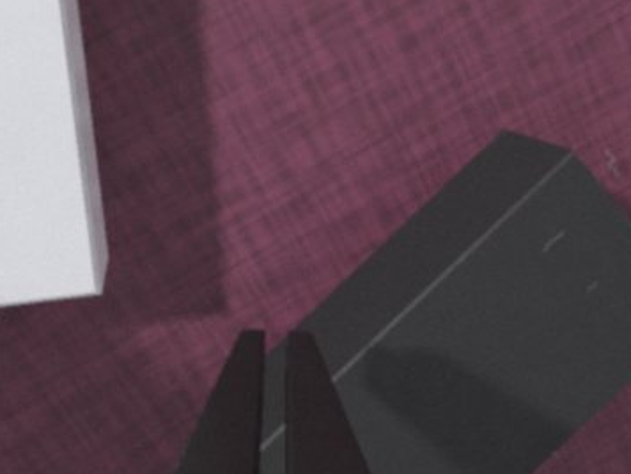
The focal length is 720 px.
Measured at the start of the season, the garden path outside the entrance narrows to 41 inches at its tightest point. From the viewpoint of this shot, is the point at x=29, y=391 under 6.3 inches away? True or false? True
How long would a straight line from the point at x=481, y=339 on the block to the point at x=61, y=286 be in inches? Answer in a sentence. A string stretched from the point at x=481, y=339 on the block to the point at x=61, y=286 would measure 2.8 inches.
